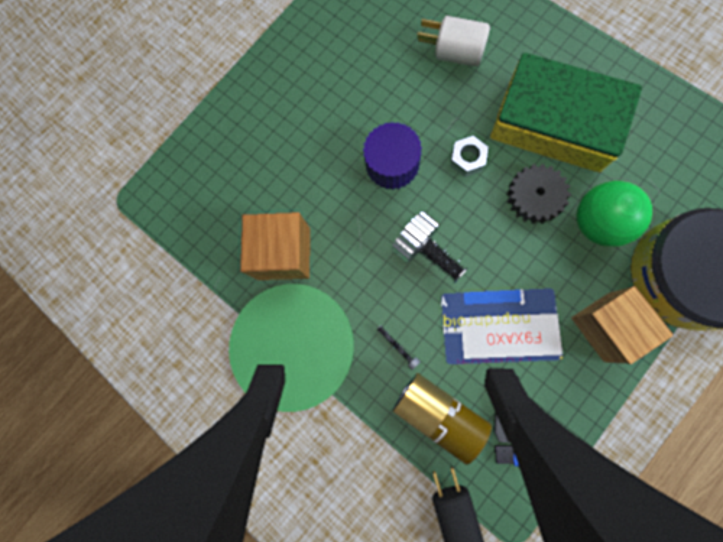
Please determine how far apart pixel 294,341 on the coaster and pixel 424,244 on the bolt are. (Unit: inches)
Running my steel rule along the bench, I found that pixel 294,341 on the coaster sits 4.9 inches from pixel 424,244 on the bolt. 4.9 inches.
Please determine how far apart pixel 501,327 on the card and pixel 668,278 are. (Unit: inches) About 4.5 inches.
